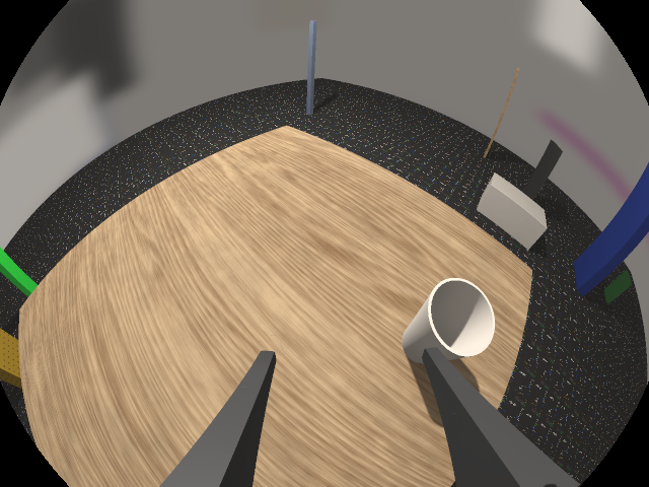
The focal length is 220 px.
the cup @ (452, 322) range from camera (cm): 22
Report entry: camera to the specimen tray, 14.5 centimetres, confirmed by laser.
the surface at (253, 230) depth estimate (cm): 34.3
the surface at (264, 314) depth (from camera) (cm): 25.8
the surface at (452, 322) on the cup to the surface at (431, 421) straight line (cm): 12.6
